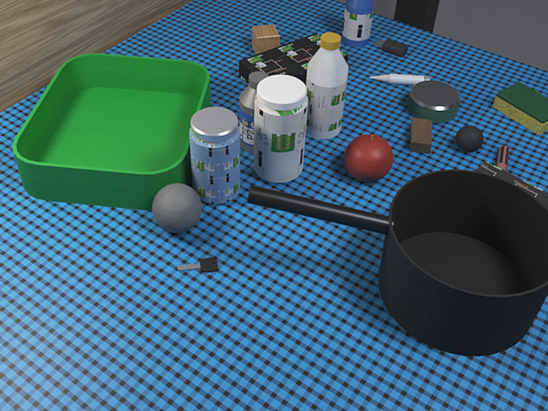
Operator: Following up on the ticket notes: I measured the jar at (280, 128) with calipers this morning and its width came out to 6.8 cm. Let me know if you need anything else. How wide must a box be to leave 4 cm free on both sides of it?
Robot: That would be 14.8 cm.
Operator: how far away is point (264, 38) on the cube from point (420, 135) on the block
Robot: The direct distance between point (420, 135) on the block and point (264, 38) on the cube works out to 33.4 cm.
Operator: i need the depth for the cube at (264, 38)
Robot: The z-distance from the camera to the cube at (264, 38) is 115 cm.
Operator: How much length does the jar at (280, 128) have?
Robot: Along its longest axis, the jar at (280, 128) measures 14.9 cm.
